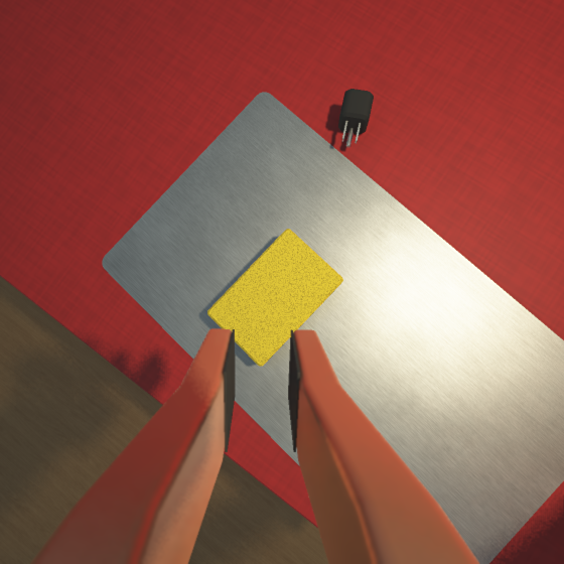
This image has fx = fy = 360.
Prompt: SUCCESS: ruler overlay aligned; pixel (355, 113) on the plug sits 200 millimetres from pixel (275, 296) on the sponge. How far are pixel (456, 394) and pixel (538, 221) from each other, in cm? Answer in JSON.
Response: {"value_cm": 19.7}

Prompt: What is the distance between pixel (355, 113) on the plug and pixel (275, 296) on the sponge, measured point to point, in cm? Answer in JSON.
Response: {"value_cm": 20}

